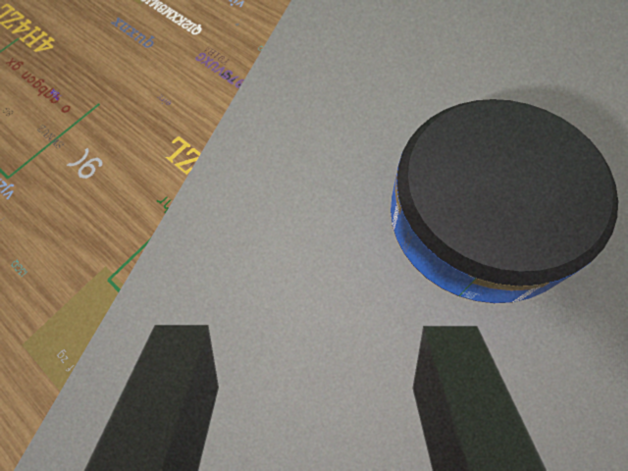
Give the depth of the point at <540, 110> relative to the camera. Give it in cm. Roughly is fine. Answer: 18 centimetres.
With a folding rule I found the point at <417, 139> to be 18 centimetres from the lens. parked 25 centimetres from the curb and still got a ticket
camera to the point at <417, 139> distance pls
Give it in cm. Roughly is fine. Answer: 18 centimetres.
